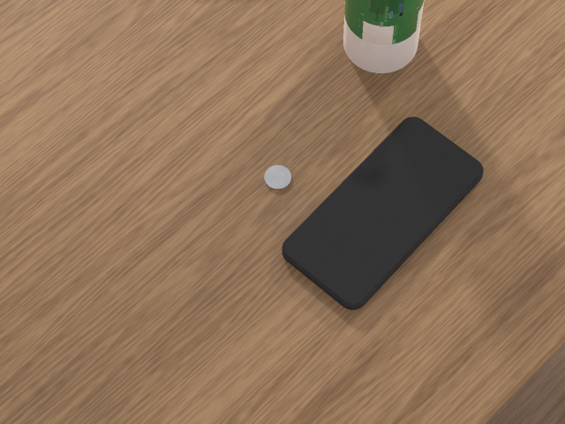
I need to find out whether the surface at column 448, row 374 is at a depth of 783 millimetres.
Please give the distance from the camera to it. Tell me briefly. The camera is 932 millimetres from the surface at column 448, row 374.
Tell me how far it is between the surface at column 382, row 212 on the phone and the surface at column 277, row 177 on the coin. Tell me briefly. It's about 86 millimetres.
